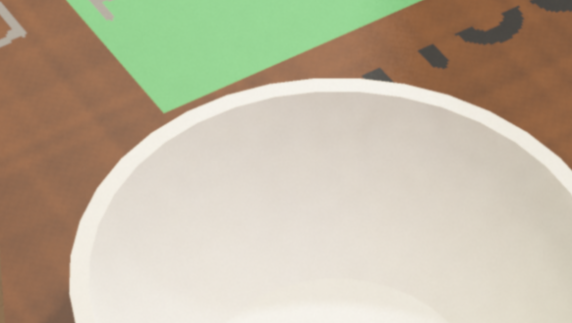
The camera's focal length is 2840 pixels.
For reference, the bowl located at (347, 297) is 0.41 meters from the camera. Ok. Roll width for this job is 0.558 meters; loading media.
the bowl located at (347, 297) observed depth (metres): 0.41
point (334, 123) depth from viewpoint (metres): 0.41
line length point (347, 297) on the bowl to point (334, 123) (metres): 0.025
